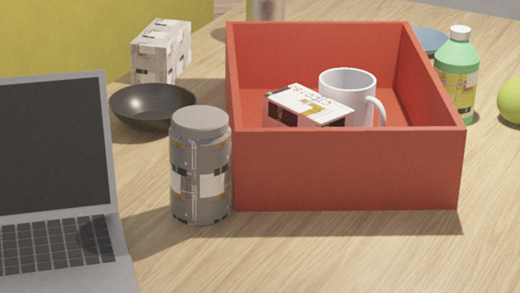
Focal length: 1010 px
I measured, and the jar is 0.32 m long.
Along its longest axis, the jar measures 0.32 m.
